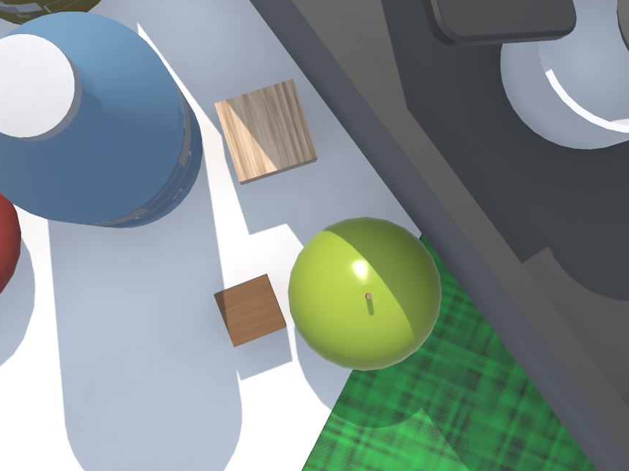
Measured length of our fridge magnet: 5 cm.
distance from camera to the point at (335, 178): 78 cm
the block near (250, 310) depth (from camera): 75 cm
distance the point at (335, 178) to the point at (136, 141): 22 cm
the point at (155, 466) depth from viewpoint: 78 cm
